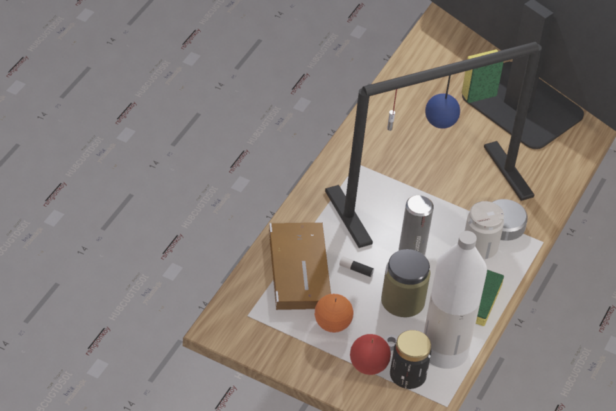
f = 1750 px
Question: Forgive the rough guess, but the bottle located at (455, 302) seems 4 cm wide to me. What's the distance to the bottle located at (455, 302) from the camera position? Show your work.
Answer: Physical span ~ 8.5 cm
Opposite edges: (431, 294), (479, 304)
Span in pixels = sqrt((479 - 431)**2 + (304 - 294)**2) = 49 px
Depth = focal length * physical span / span in pixels = 1750 * 8.5 / 49 = 303.6 cm
